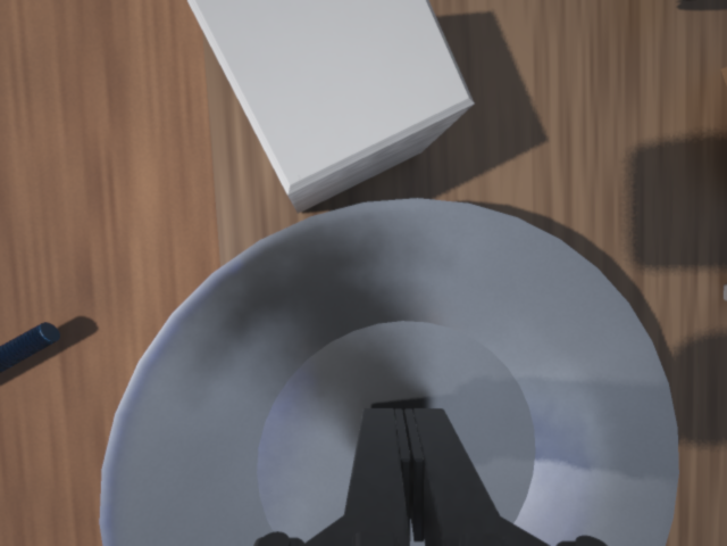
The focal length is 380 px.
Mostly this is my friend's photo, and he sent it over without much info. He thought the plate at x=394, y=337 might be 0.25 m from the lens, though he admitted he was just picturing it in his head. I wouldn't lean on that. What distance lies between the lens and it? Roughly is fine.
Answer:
Roughly 0.11 m
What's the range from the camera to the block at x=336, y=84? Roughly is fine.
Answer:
Roughly 0.07 m
